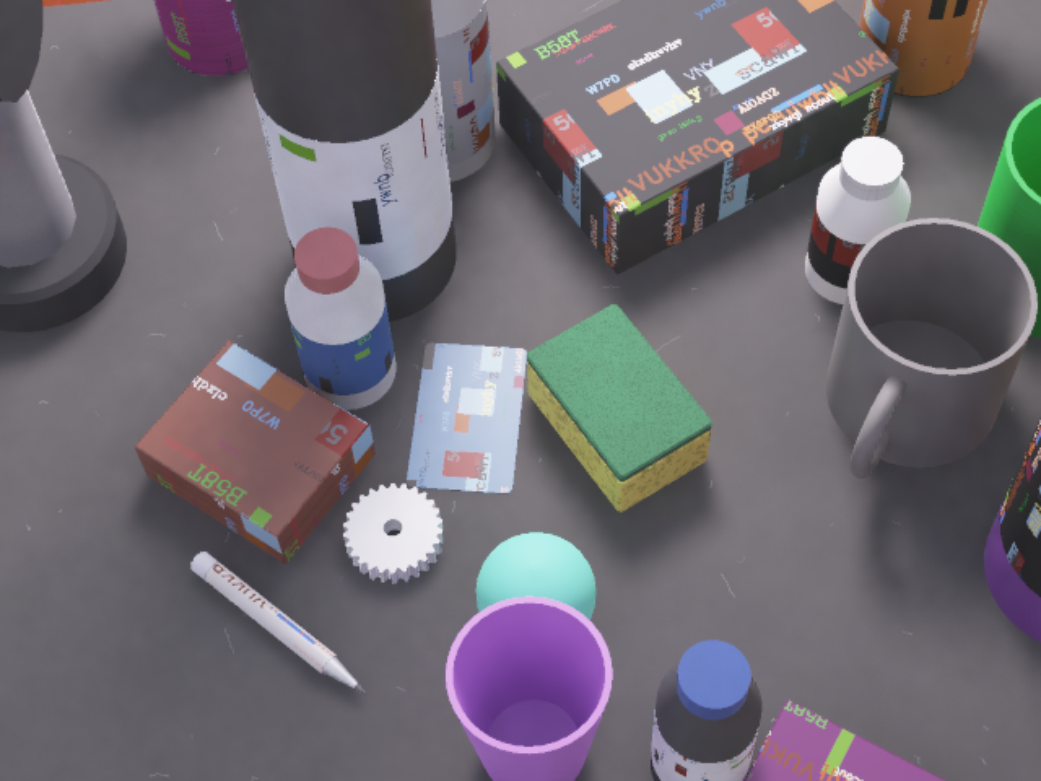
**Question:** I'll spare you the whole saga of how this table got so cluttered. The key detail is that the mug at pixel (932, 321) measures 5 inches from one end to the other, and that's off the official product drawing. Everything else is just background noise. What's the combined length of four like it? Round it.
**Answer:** 20 inches

